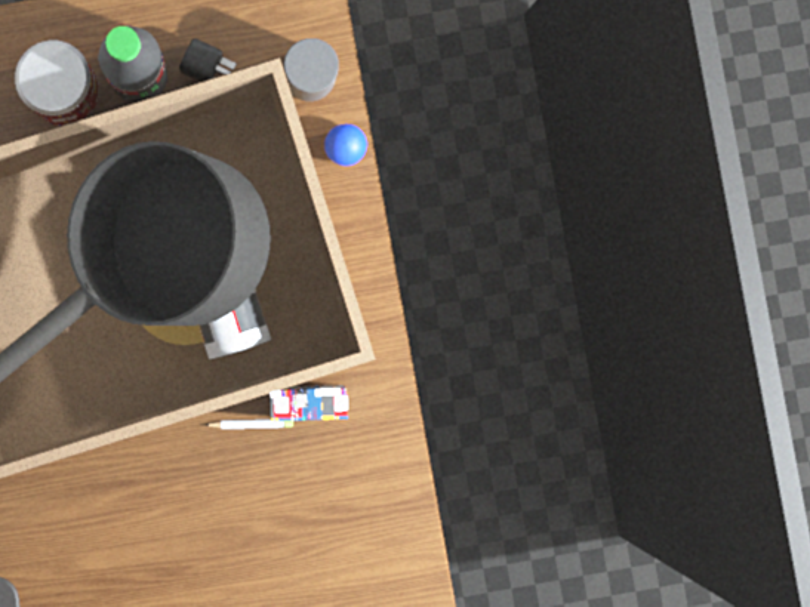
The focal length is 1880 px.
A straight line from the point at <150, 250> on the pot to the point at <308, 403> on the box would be 0.22 m long.
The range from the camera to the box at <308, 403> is 1.86 m.
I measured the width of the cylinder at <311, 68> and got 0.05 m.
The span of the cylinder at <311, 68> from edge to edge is 0.05 m.
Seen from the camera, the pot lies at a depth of 1.77 m.
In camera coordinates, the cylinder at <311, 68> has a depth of 1.82 m.
